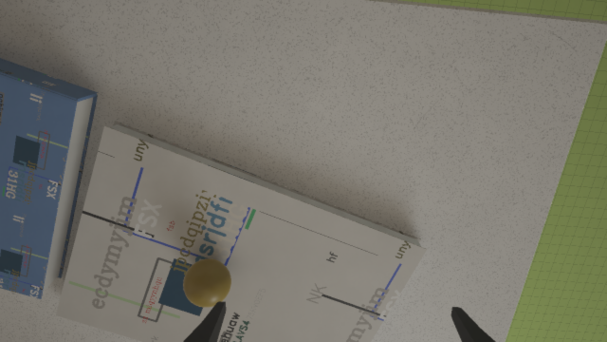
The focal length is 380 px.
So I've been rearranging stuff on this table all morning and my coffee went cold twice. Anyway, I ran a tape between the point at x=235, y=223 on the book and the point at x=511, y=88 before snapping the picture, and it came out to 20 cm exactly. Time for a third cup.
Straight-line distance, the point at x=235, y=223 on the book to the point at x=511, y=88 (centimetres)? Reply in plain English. I'll go with the given 20 cm.
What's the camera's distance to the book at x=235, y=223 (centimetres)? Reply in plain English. It's 25.9 cm away.
